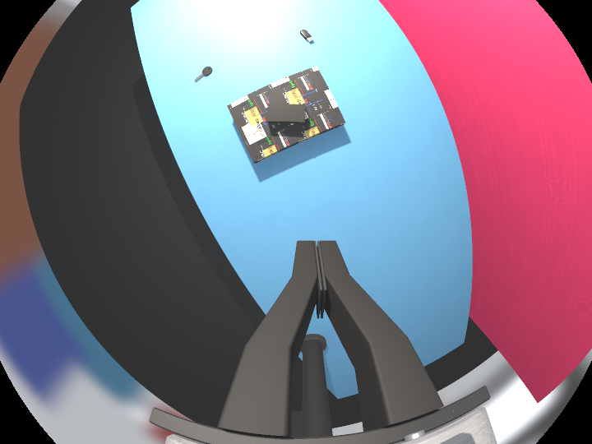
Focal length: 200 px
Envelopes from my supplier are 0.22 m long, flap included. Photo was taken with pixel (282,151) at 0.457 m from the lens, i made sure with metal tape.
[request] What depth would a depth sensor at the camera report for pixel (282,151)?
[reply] 0.457 m from the camera.
